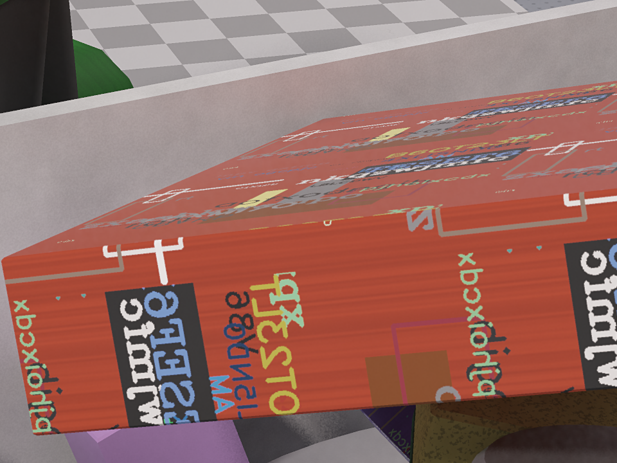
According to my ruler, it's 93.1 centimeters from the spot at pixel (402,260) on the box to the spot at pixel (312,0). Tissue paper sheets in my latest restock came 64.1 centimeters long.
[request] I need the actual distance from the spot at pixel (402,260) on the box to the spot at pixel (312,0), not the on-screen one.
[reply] 93.1 centimeters.
